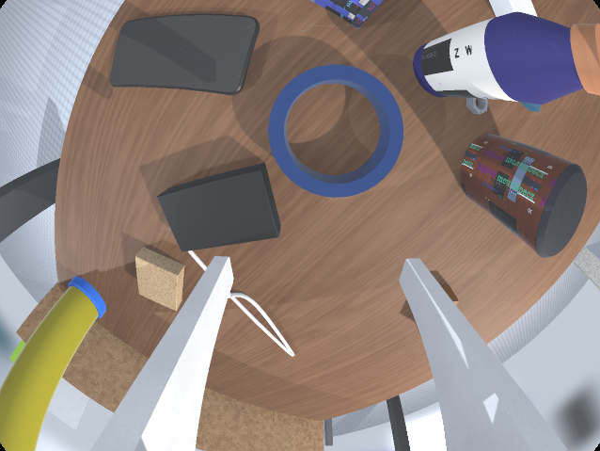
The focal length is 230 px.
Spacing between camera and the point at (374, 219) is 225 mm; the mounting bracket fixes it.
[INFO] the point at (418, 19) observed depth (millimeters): 128
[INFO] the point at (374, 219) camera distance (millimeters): 225
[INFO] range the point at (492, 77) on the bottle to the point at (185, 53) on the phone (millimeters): 224
